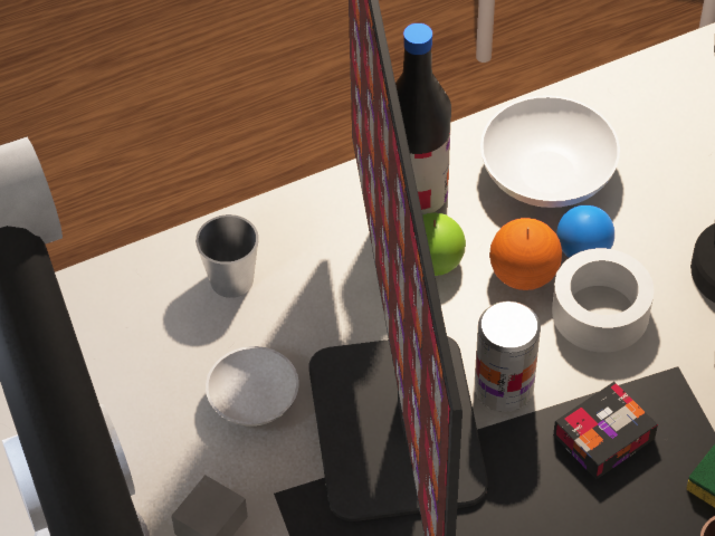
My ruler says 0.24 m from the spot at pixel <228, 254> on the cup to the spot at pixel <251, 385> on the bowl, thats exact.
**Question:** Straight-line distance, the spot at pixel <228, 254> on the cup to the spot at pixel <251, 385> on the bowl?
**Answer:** 0.24 m.

